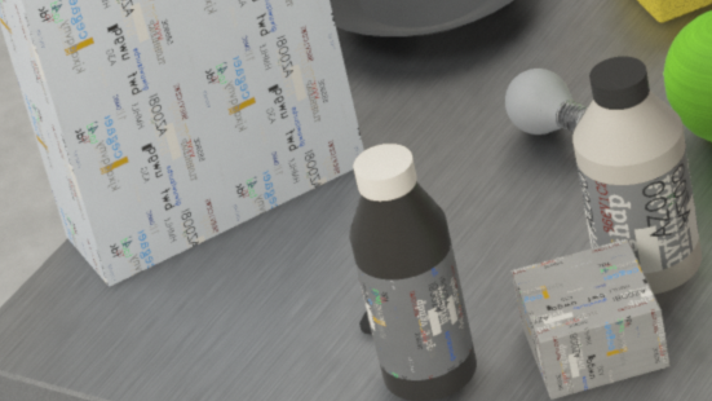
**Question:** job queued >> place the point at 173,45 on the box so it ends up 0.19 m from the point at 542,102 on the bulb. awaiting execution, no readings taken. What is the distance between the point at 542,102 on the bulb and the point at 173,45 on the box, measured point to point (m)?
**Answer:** Estimated: 0.22 m.

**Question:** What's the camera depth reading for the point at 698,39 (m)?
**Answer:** Close to 1.6 m.

